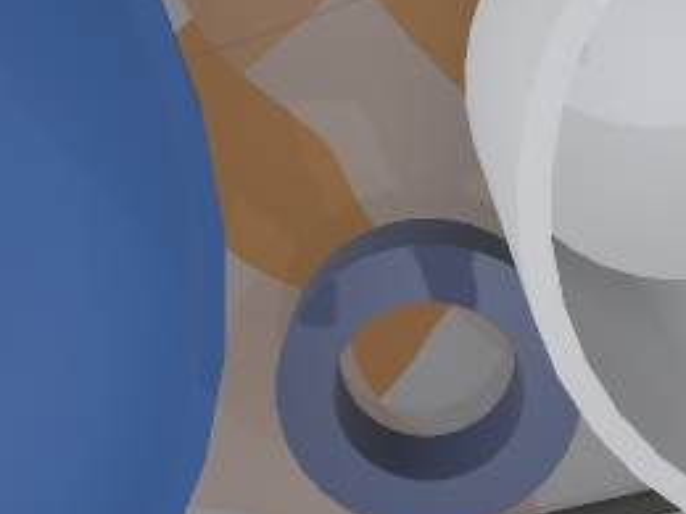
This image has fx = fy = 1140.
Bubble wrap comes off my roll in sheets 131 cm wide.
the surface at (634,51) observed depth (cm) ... 19
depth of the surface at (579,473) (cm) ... 21
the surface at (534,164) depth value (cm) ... 10
